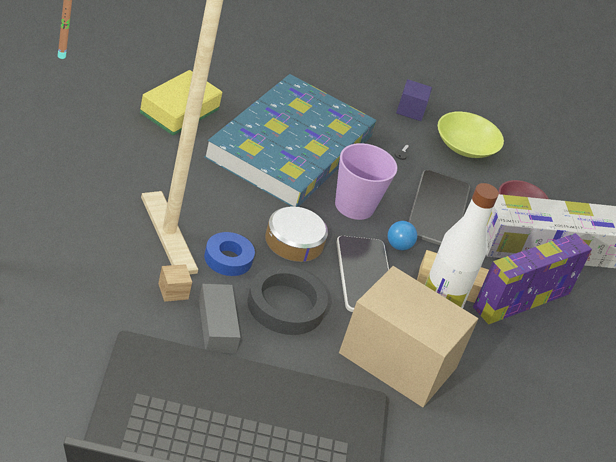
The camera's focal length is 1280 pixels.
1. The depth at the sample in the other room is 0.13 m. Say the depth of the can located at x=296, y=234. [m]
roughly 1.78 m
